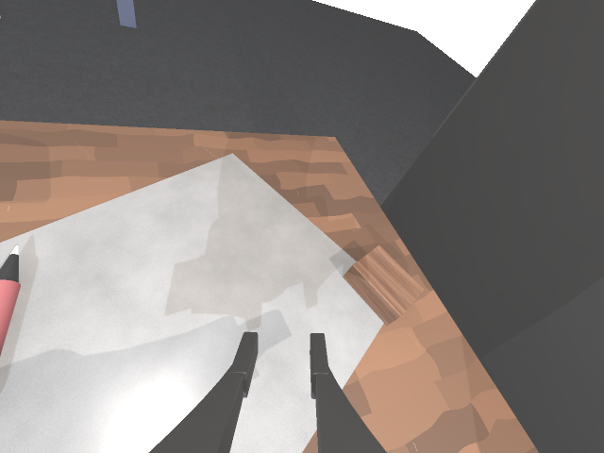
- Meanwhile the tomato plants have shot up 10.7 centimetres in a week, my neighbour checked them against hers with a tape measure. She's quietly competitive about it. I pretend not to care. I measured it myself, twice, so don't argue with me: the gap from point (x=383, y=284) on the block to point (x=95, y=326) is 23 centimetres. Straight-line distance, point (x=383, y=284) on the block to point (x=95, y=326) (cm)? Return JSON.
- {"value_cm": 23}
